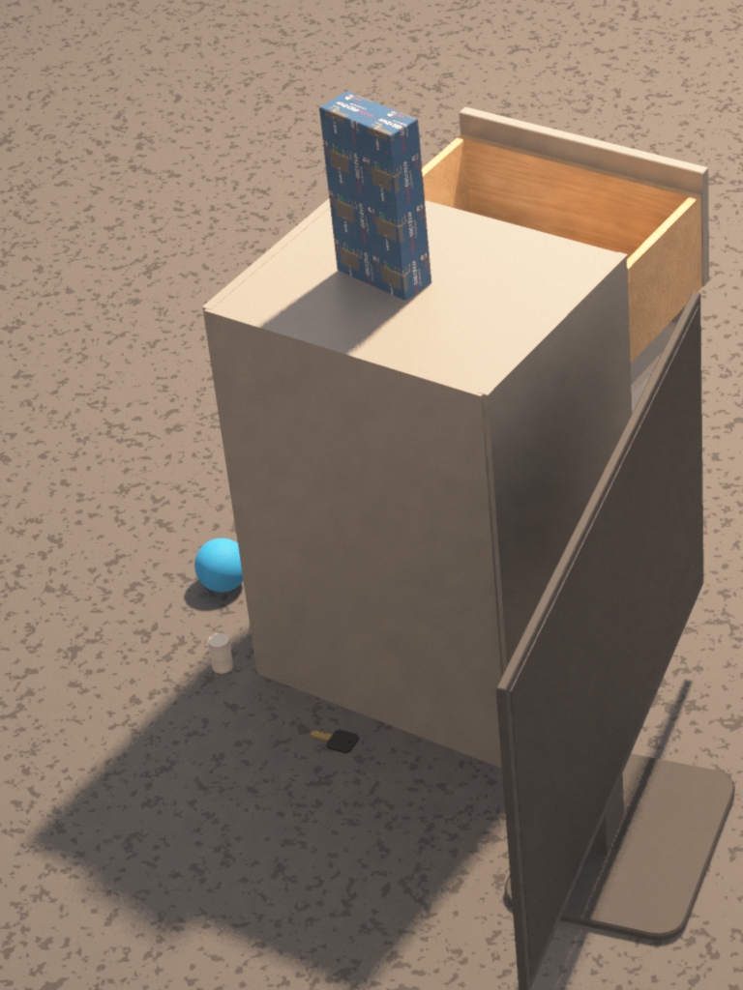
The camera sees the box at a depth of 2.36 meters.
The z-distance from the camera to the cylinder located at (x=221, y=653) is 2.69 meters.
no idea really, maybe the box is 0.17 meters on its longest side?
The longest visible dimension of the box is 0.18 meters.
